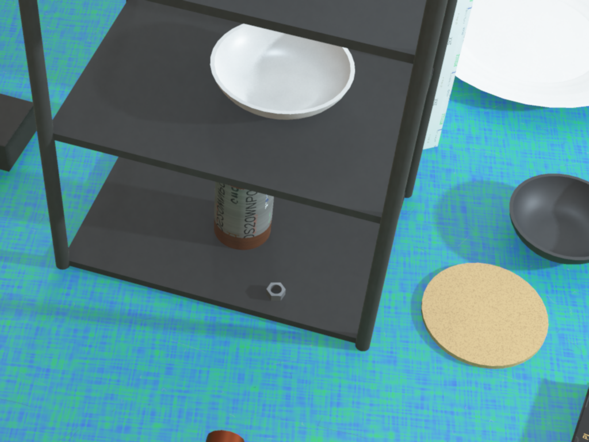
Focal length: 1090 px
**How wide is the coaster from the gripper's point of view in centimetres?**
Roughly 9.8 cm

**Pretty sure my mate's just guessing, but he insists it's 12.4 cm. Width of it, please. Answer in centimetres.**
Roughly 9.8 cm

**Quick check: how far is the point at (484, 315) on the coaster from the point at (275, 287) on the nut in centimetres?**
Roughly 16.4 cm

